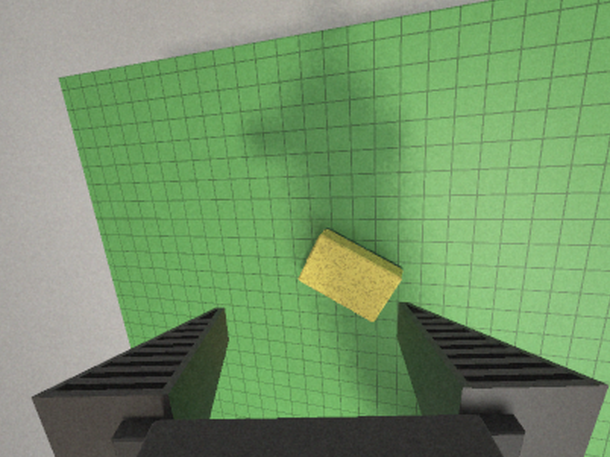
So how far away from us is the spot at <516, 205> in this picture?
Estimated at 359 mm.
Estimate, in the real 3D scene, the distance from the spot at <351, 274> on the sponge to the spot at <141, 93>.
Estimated: 348 mm.
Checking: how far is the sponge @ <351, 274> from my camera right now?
That's 397 mm.
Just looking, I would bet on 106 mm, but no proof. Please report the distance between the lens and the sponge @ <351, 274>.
About 397 mm from the camera.
